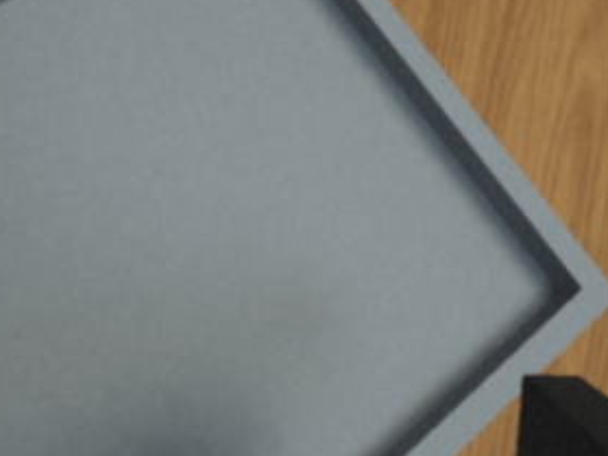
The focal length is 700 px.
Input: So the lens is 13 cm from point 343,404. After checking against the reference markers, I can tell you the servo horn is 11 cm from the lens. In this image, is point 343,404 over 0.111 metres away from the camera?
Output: yes
